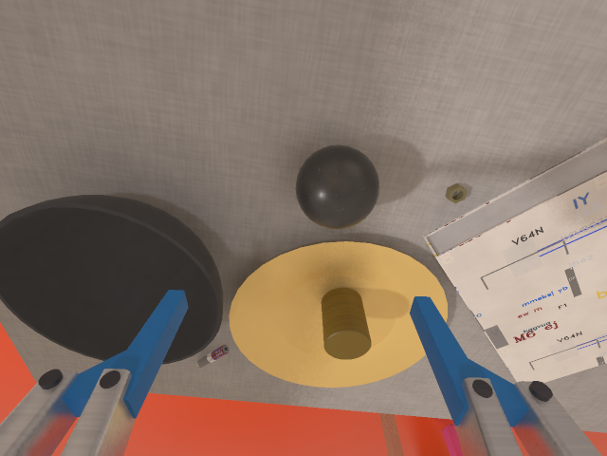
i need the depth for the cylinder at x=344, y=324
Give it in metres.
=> 0.245 metres
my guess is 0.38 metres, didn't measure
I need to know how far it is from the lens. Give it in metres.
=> 0.245 metres
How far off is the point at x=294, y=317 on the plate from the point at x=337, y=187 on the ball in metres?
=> 0.182 metres
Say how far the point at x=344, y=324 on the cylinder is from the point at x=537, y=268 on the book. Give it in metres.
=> 0.163 metres
